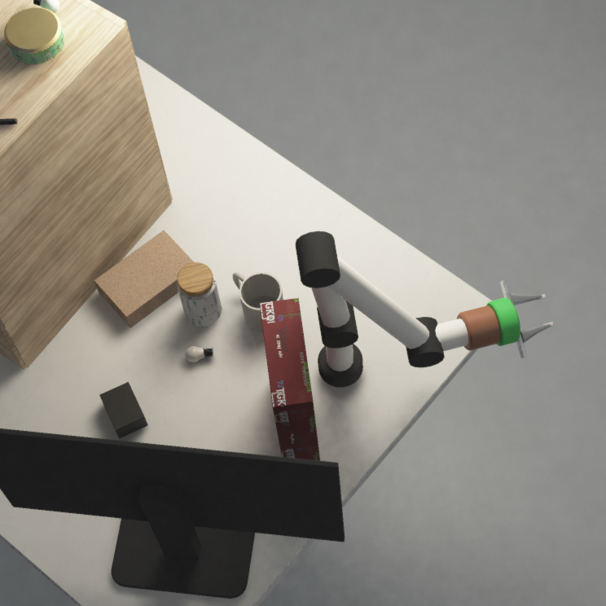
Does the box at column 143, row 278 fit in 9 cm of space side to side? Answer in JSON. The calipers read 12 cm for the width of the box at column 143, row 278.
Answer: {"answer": false}
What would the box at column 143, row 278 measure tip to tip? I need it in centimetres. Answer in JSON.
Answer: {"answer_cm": 18}
